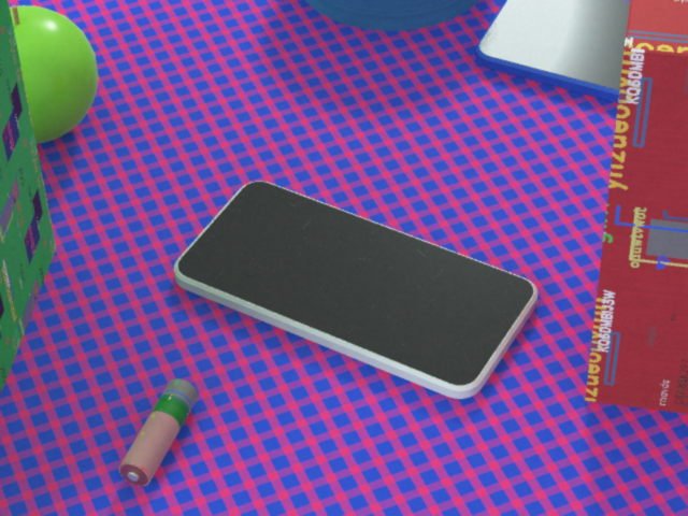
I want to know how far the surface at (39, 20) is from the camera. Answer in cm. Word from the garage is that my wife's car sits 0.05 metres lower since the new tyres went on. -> ~87.4 centimeters
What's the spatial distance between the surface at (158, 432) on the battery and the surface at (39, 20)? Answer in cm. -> ~23.6 centimeters
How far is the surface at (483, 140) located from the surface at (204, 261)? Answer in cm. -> ~16.3 centimeters
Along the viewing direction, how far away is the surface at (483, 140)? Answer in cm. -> ~90 centimeters
